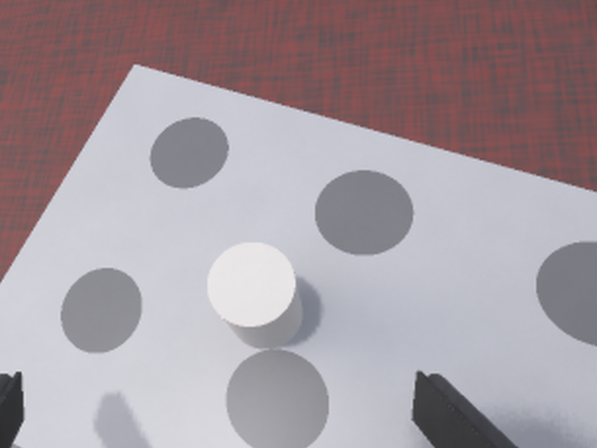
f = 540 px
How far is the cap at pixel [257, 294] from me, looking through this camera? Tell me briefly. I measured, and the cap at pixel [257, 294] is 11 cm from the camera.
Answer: Measured from the camera, the cap at pixel [257, 294] is 11 cm away.
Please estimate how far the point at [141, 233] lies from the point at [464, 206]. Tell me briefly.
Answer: Taking depth into account, the point at [141, 233] and the point at [464, 206] are 8 cm apart.
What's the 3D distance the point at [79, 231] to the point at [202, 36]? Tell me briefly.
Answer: The 3D distance between the point at [79, 231] and the point at [202, 36] comes to 7 cm.
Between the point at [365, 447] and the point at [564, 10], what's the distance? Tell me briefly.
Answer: A string stretched from the point at [365, 447] to the point at [564, 10] would measure 12 cm.
